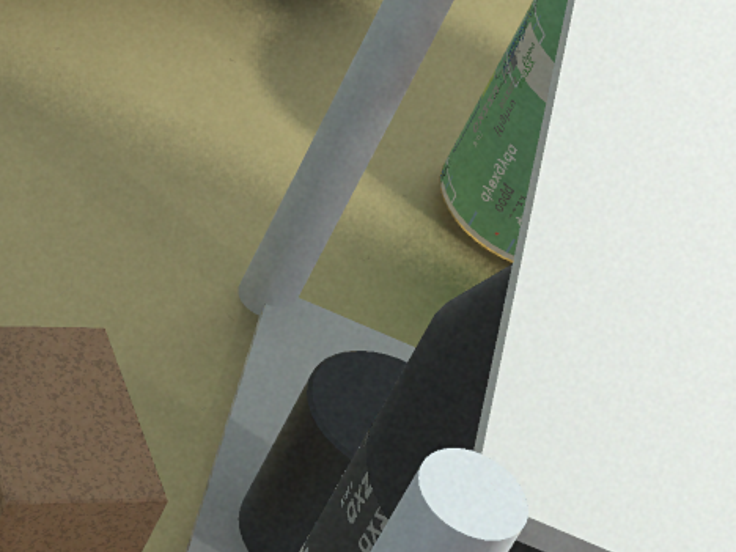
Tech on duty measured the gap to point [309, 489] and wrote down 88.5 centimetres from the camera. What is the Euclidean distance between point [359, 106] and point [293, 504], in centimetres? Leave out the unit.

13.3

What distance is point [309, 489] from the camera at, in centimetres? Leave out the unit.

88.5

